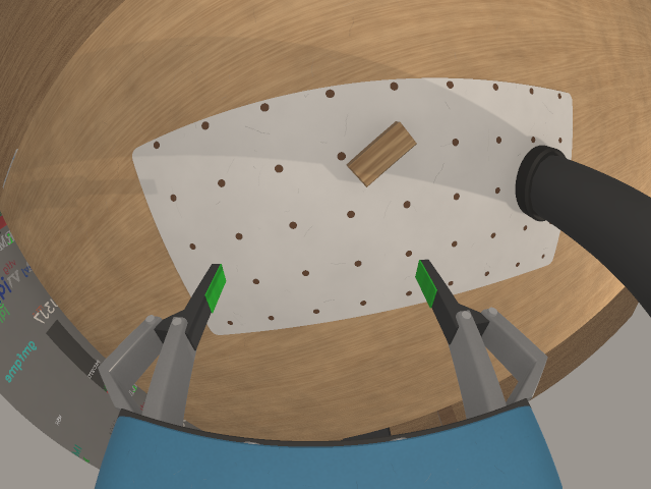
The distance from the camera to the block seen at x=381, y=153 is 198 mm.
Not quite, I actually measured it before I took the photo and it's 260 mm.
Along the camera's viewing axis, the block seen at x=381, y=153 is 260 mm out.
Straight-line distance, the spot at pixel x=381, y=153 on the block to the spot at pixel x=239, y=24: 220 mm.
